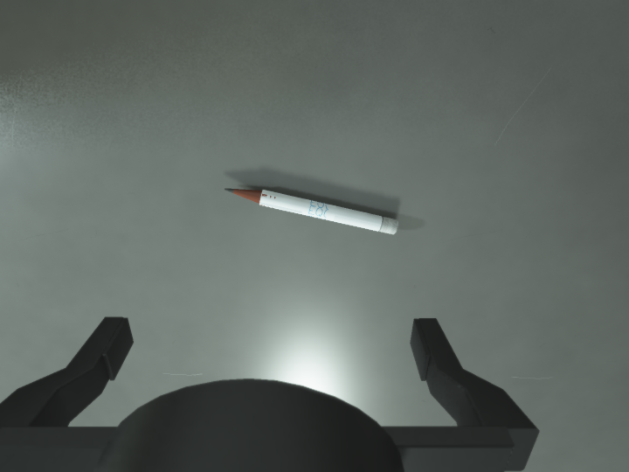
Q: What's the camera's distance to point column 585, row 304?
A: 35 cm
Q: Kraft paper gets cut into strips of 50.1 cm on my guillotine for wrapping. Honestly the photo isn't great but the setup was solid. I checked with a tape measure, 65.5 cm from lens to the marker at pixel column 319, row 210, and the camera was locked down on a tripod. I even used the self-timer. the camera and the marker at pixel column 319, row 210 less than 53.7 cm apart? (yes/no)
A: no
